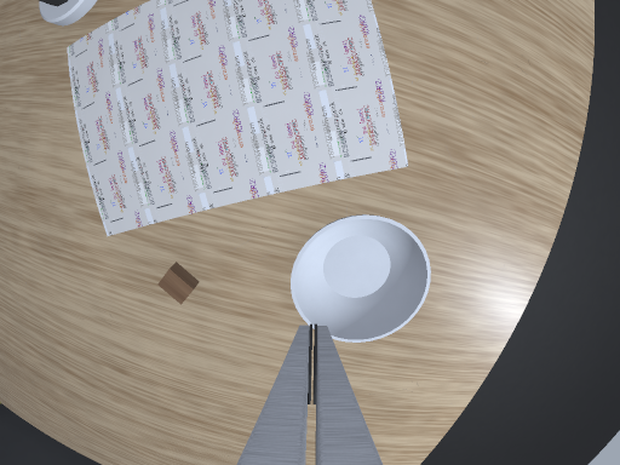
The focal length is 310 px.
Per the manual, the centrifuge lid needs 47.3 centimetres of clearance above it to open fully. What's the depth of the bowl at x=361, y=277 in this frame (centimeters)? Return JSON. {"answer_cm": 27.5}
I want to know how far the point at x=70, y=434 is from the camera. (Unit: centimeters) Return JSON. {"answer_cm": 40}
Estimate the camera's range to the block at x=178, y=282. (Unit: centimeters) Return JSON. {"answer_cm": 26.6}
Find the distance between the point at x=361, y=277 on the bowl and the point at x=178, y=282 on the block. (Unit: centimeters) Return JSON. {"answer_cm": 16.8}
